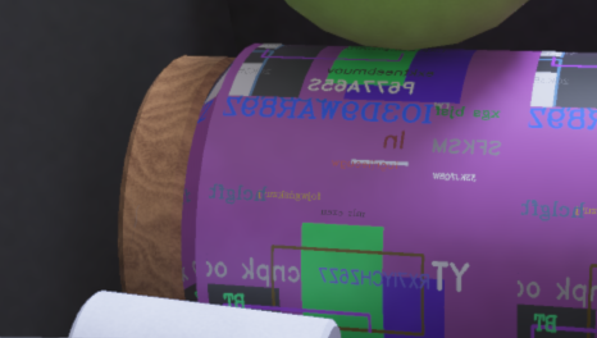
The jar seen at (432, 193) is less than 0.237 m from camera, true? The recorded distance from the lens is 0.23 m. yes
